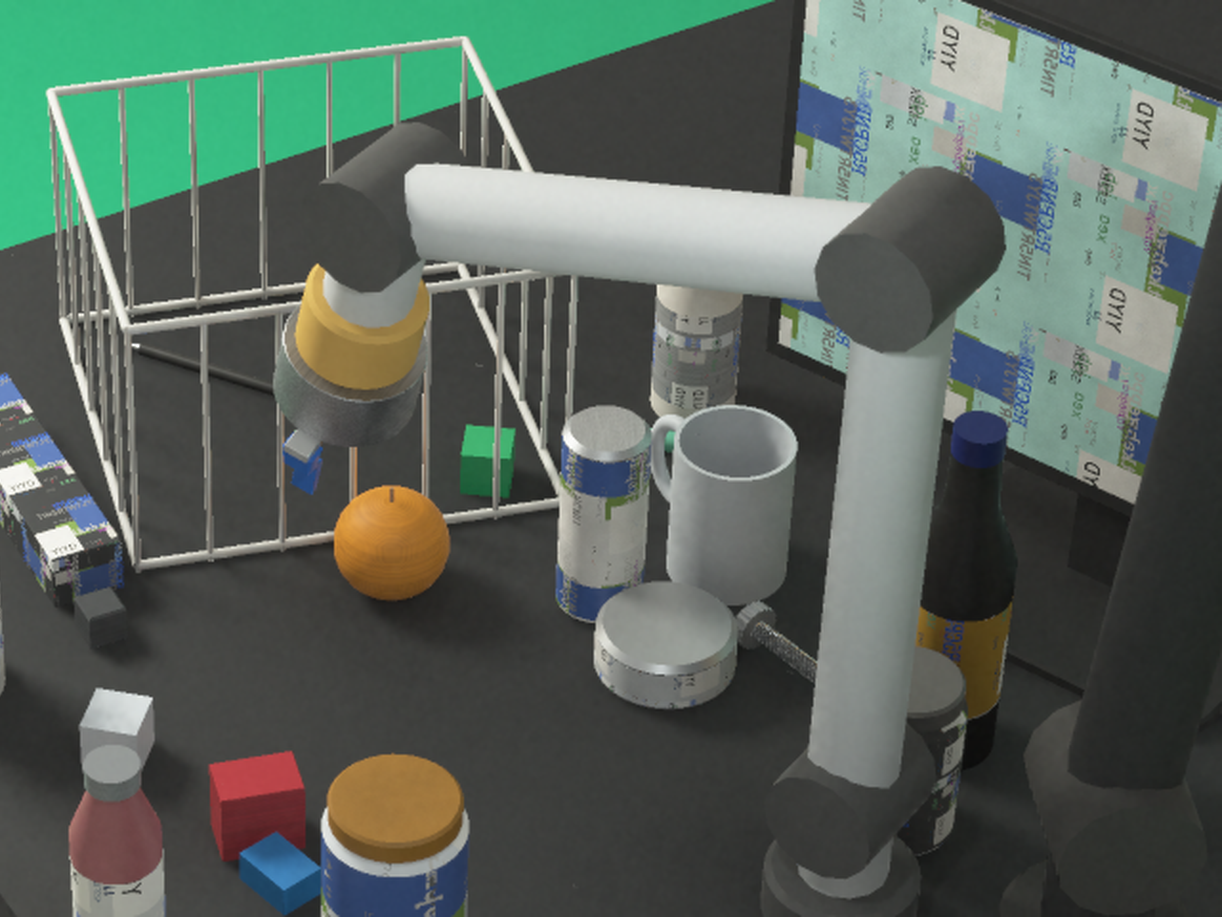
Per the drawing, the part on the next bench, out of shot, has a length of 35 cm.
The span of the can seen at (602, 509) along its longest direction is 13 cm.
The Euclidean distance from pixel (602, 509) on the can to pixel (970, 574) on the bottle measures 24 cm.
